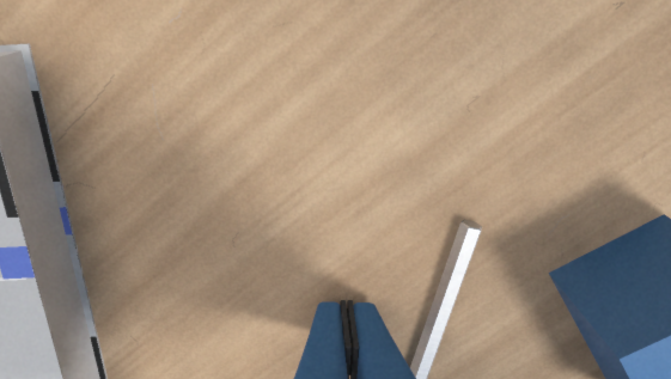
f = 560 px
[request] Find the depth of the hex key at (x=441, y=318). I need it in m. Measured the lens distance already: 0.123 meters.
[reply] 0.123
